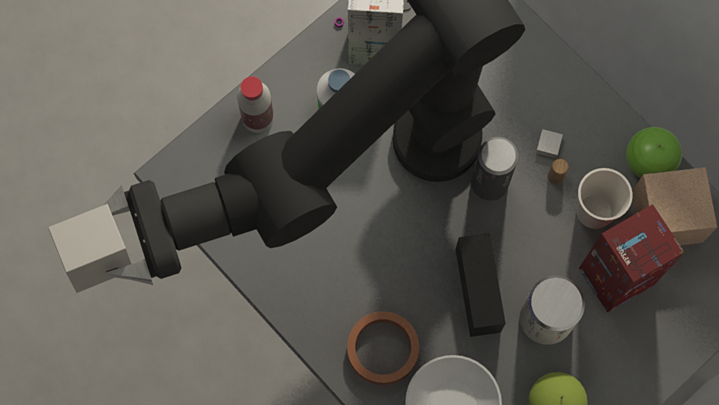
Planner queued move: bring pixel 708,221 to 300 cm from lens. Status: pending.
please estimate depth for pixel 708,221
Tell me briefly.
Measured from the camera, pixel 708,221 is 192 cm away.
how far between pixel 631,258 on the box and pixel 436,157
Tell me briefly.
The vector from pixel 631,258 on the box to pixel 436,157 has a length of 33 cm.
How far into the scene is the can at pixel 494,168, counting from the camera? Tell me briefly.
The can at pixel 494,168 has a depth from the camera of 189 cm.
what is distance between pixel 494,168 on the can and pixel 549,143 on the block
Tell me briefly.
Between pixel 494,168 on the can and pixel 549,143 on the block, the distance is 17 cm.
